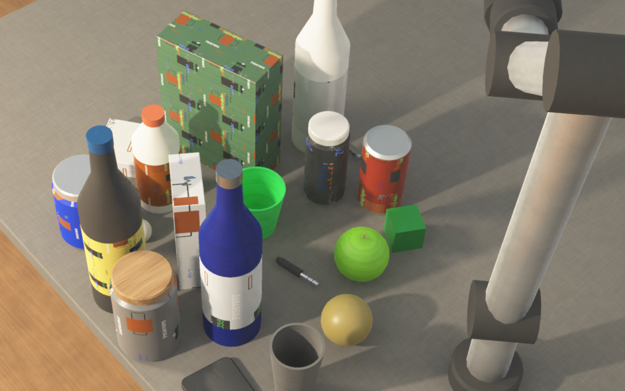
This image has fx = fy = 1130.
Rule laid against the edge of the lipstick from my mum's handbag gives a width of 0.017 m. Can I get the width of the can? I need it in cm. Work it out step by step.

Distance ~ 156.0 cm
Endpoints: (360, 166), (407, 172)
Apparent size = sqrt((407 - 360)**2 + (172 - 166)**2) = 47 px
Real size = distance * apparent size / focal length = 156.0 * 47 / 1130 = 6.5 cm
